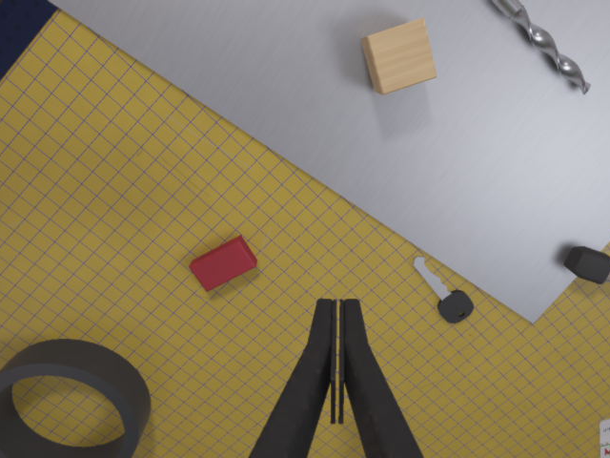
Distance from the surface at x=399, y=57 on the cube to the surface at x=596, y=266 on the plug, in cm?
about 16.9 centimeters

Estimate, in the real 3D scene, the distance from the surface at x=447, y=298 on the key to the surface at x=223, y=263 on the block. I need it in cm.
about 13.6 centimeters

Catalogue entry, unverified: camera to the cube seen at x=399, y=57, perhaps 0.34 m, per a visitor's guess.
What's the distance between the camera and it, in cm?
about 20.6 centimeters

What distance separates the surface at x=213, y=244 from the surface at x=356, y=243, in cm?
about 8.2 centimeters

